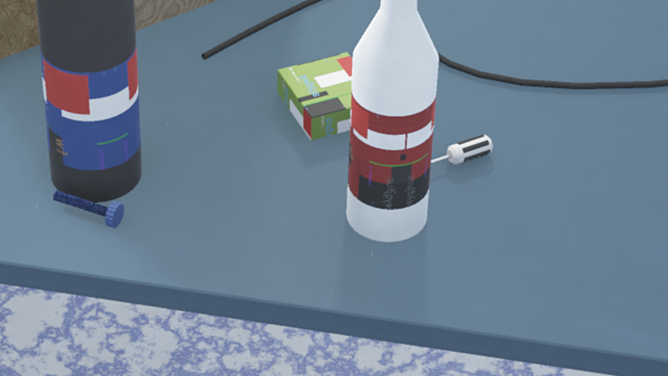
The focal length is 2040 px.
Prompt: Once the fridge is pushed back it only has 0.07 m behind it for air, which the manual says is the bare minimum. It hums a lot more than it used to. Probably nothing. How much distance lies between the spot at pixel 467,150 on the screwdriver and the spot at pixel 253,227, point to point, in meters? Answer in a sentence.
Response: The distance from the spot at pixel 467,150 on the screwdriver to the spot at pixel 253,227 is 0.23 m.

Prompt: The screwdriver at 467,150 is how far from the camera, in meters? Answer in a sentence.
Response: The range from the camera to the screwdriver at 467,150 is 1.97 m.

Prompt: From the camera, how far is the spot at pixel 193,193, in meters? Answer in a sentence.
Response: Seen from the camera, the spot at pixel 193,193 lies at a depth of 1.94 m.

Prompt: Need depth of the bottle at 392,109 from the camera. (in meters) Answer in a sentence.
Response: The range from the camera to the bottle at 392,109 is 1.79 m.

